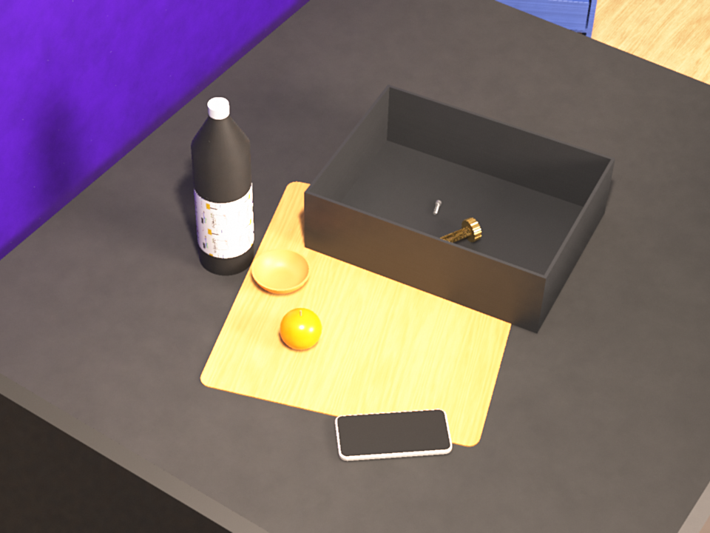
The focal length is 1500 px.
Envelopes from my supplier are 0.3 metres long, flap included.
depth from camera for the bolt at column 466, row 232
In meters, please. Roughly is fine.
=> 2.4
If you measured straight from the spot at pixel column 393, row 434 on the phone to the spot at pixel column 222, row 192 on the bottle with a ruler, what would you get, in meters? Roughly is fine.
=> 0.4
